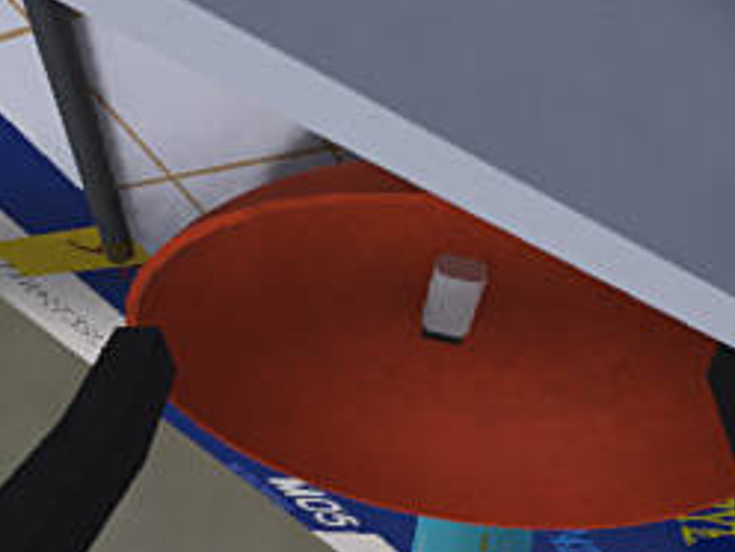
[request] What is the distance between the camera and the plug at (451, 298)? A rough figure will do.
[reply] ~23 centimetres
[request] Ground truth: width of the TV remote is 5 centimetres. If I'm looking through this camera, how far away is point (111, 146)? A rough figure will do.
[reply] ~22 centimetres
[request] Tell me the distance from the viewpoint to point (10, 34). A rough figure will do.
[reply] ~19 centimetres
